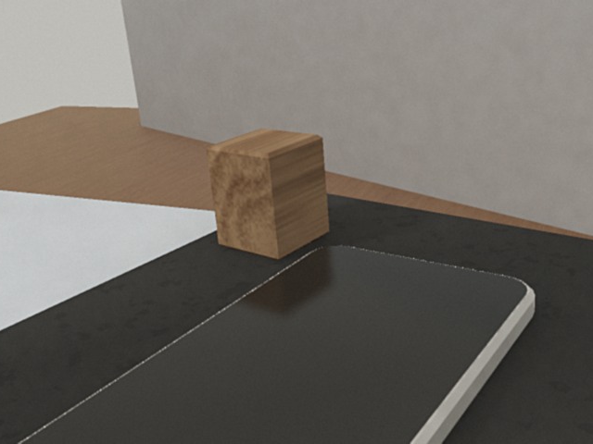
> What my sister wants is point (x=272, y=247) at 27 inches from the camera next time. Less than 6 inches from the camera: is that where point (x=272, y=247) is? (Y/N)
N
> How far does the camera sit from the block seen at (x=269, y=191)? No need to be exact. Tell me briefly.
About 9 inches from the camera.
